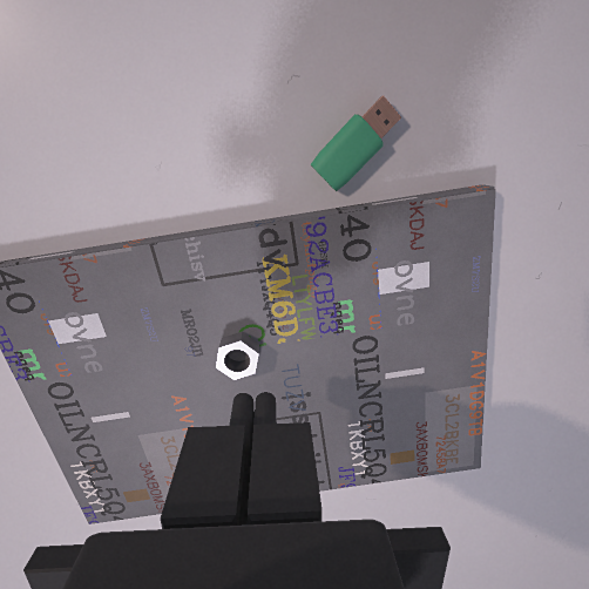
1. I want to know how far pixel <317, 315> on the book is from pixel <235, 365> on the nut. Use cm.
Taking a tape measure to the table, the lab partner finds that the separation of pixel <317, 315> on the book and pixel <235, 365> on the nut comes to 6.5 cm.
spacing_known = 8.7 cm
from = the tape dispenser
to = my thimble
6.5 cm
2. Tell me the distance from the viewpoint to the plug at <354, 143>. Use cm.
Roughly 20.5 cm
